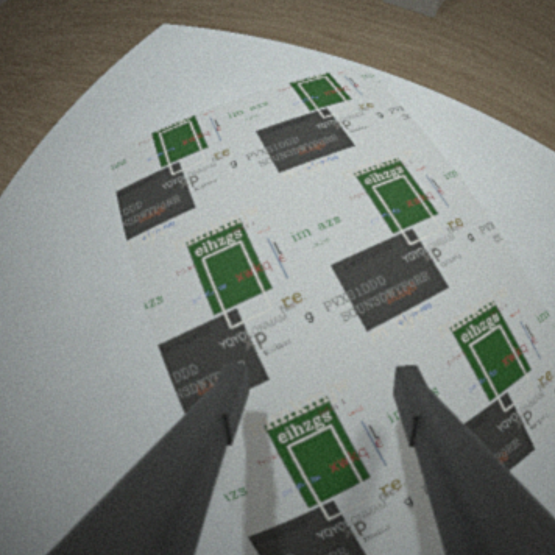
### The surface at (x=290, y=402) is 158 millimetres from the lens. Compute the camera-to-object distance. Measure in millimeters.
158

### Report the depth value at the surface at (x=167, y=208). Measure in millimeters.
200

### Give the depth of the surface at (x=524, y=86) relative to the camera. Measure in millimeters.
1135

